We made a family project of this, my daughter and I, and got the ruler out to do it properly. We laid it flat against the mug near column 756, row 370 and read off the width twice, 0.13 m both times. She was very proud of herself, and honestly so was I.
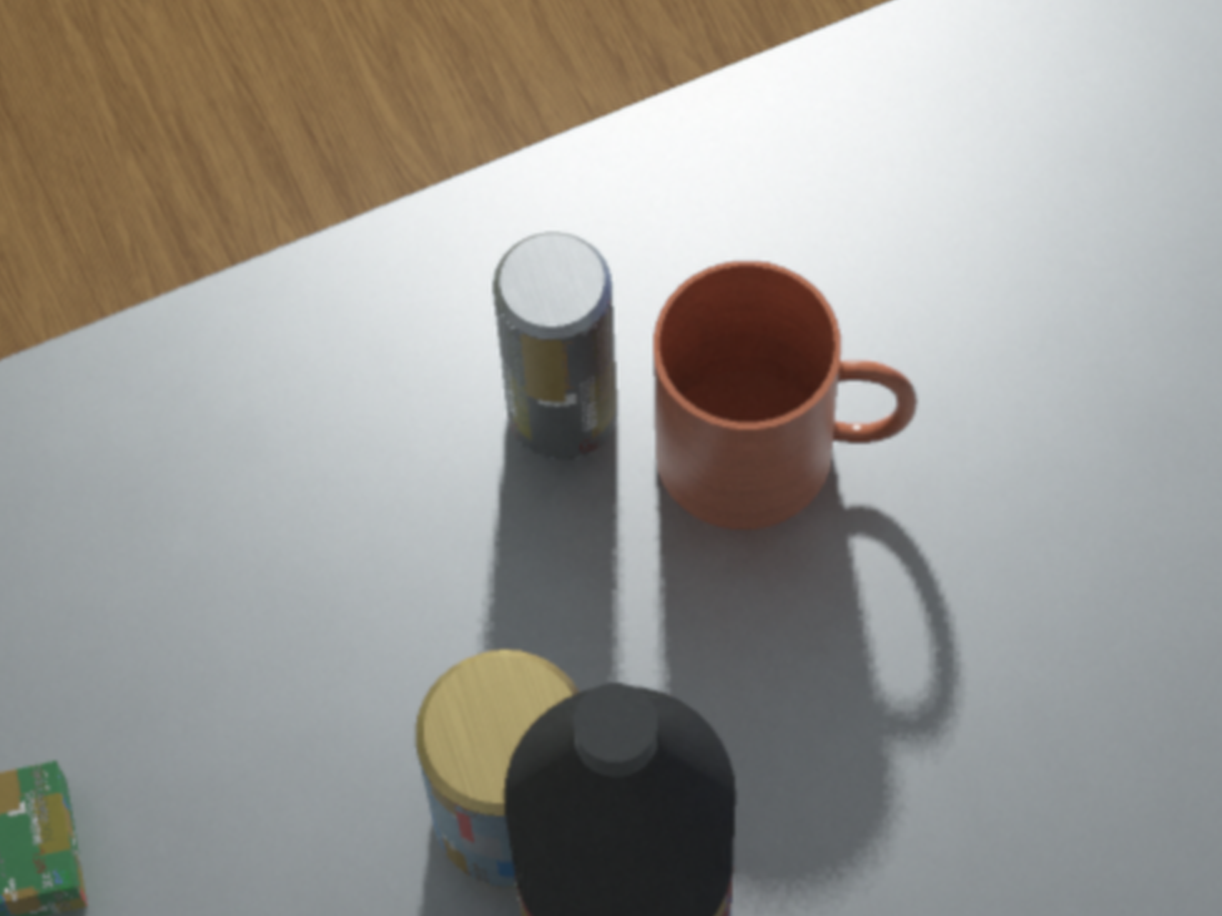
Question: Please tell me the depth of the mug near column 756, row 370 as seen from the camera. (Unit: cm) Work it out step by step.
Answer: Real size: about 13.0 cm (as stated)
Opposite edges: (665, 482), (833, 314)
Apparent size = sqrt((833 - 665)^2 + (482 - 314)^2) = 238 px
Focal length: about 3270 px
Depth = focal length * real size / apparent size = 3270 * 13.0 / 238 = 178.6 cm
